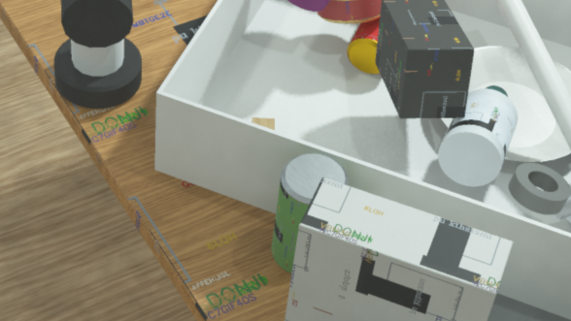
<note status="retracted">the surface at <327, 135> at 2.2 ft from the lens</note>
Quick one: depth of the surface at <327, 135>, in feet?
roughly 4.8 ft
